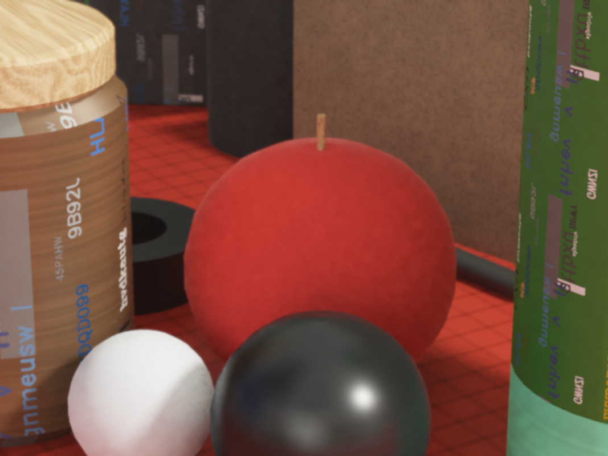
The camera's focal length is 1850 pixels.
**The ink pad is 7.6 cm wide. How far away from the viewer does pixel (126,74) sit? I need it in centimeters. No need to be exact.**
About 81 cm.

